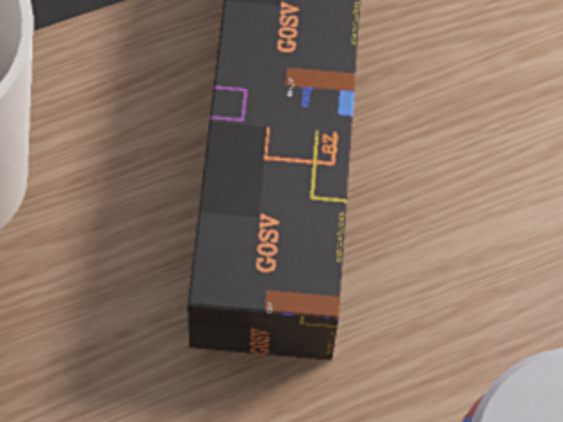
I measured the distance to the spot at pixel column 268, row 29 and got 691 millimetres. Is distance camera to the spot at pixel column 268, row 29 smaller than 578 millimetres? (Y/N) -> N
